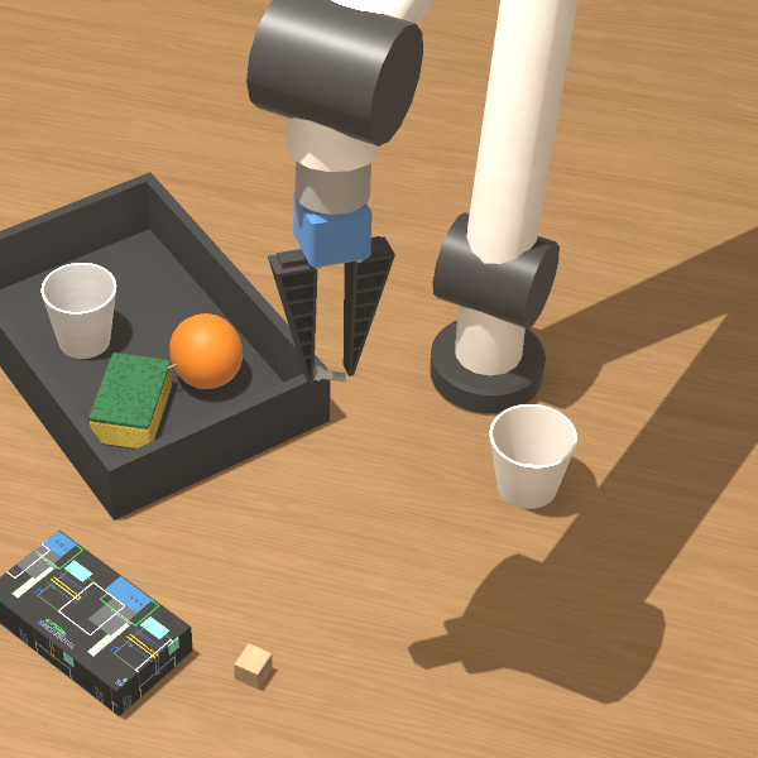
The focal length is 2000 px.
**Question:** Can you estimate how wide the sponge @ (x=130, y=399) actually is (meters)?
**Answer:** 0.07

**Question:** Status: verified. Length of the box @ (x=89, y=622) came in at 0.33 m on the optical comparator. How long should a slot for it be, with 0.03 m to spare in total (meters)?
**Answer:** 0.36

